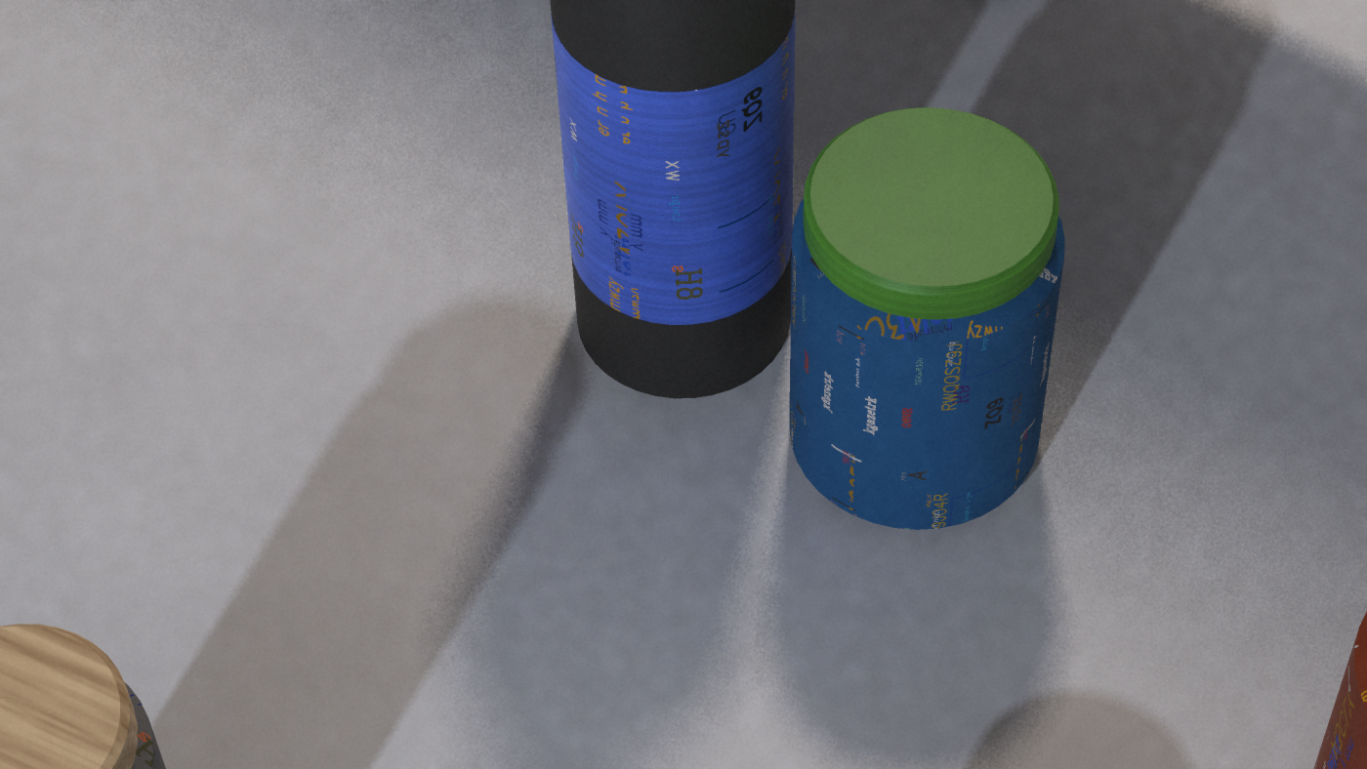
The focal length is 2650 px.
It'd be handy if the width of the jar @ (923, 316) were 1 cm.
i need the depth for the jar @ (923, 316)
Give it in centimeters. Approx. 79.5 cm
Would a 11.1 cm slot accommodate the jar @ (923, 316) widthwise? Yes
